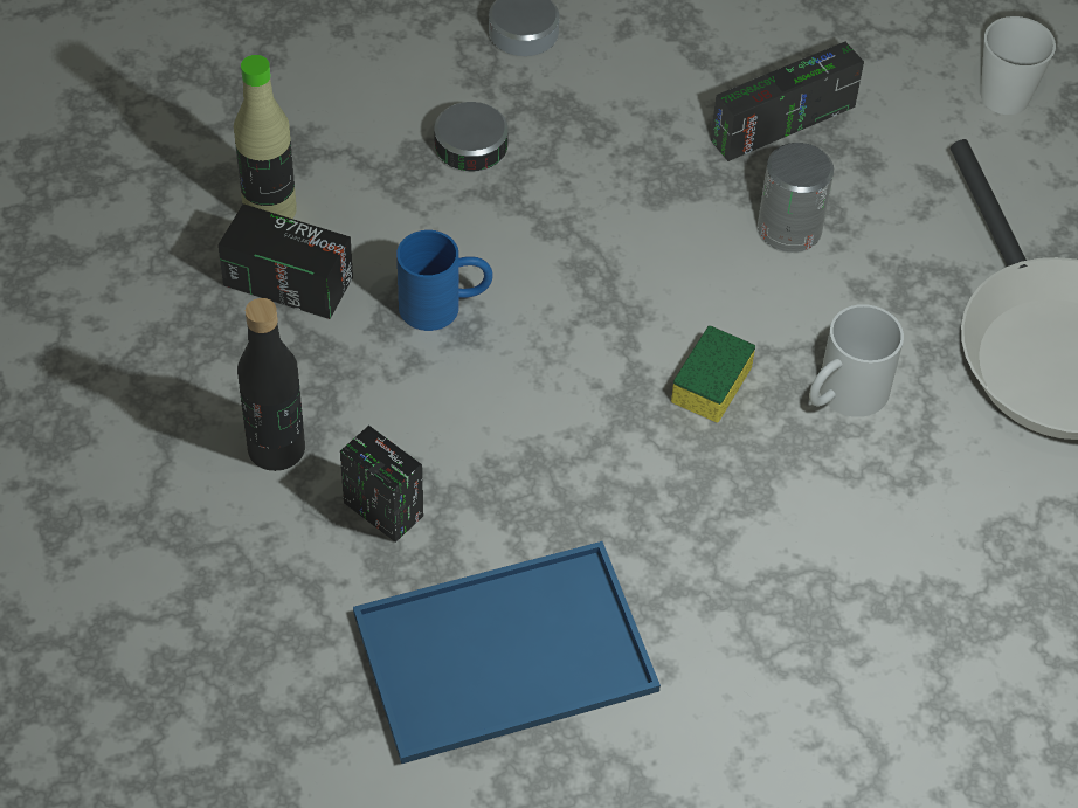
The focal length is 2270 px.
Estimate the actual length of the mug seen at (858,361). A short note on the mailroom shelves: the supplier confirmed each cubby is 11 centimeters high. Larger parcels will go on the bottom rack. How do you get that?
Distance ≈ 241.8 cm
Opposite edges: (843, 413), (877, 307)
Apparent size = √((877 − 843)² + (413 − 307)²) = 111 px
True size = distance × apparent size / focal length = 241.8 × 111 / 2270 = 11.8 cm
